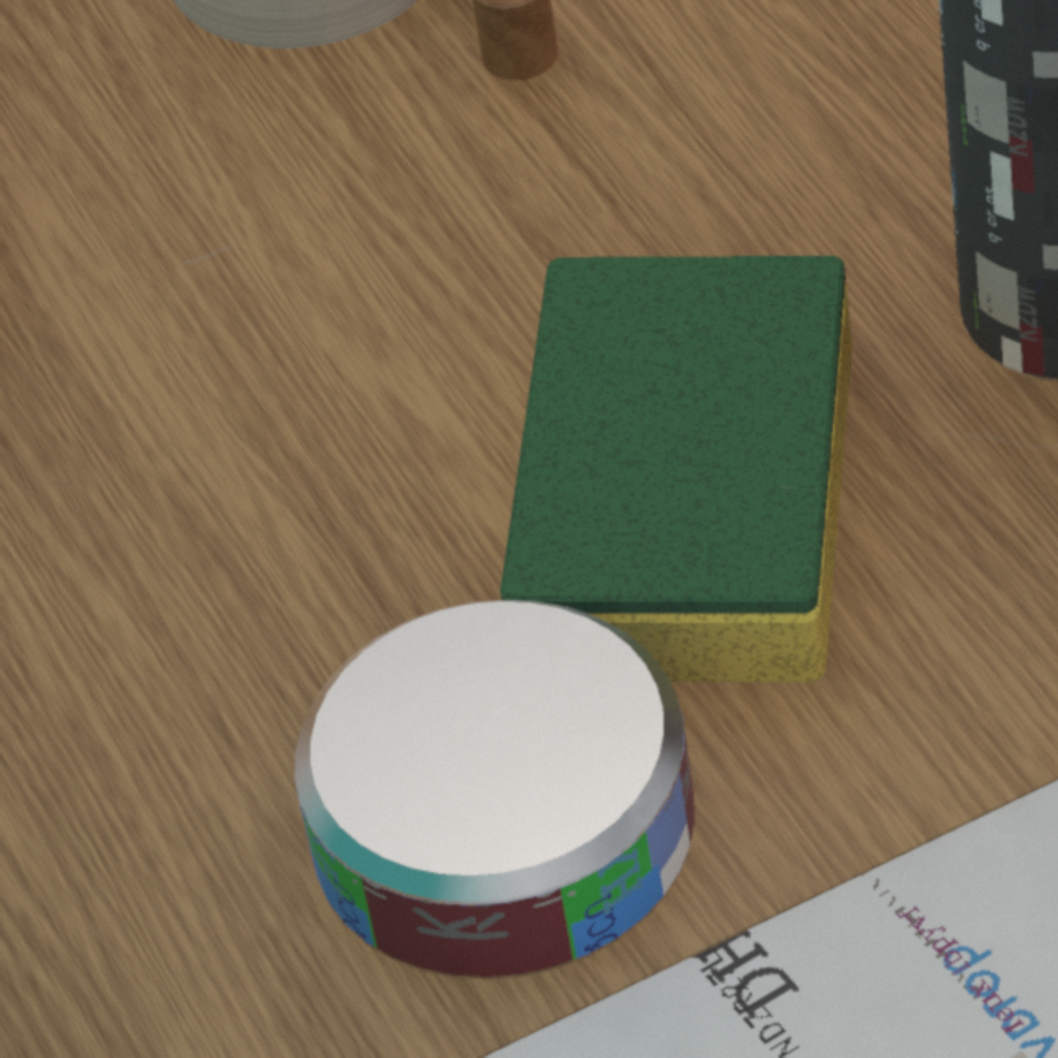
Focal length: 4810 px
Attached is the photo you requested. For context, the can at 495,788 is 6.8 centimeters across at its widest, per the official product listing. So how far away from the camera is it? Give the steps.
Physical size = 6.8 cm (from the question)
Endpoints: (306, 827), (687, 751)
Size in the image = √((687 − 306)² + (827 − 751)²) = 389 px
Distance = focal length × physical size ÷ size in the image = 4810 × 6.8 ÷ 389 = 84.1 cm
